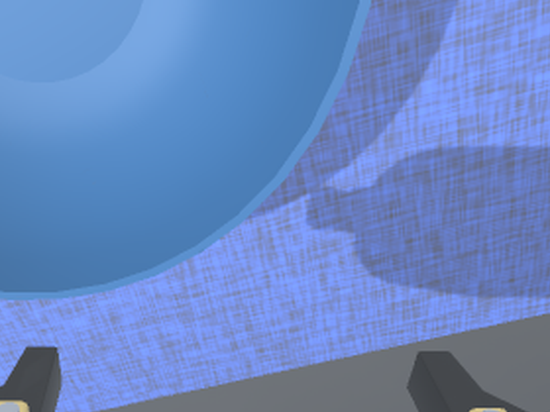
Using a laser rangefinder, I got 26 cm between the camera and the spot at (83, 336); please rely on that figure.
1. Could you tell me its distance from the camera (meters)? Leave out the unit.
0.26
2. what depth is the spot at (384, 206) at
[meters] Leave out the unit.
0.259
